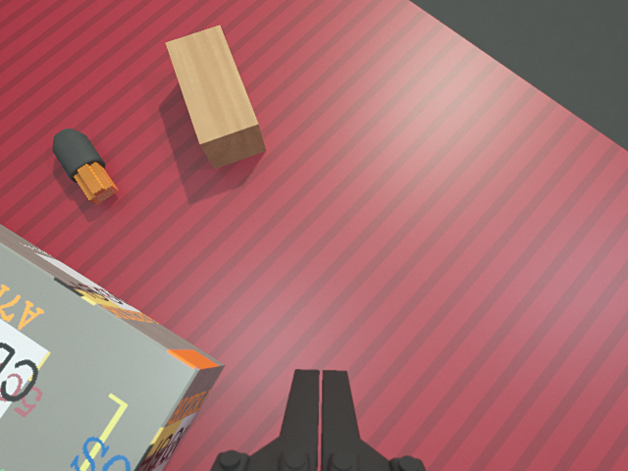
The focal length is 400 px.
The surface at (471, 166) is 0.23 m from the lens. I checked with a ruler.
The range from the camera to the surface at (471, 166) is 0.23 m.
